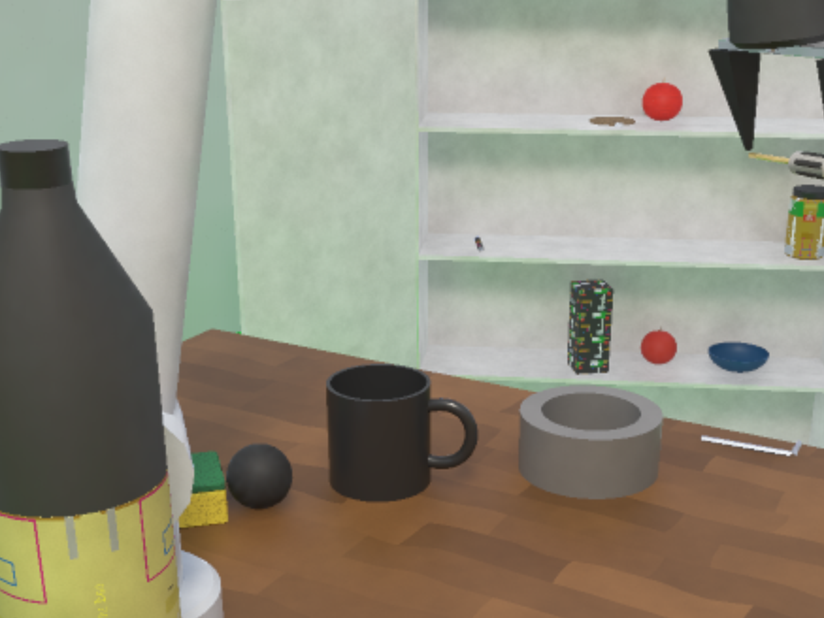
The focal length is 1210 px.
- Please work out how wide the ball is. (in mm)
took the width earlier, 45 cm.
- Roughly 45 millimetres. The 45 cm figure must have the wrong number or unit.
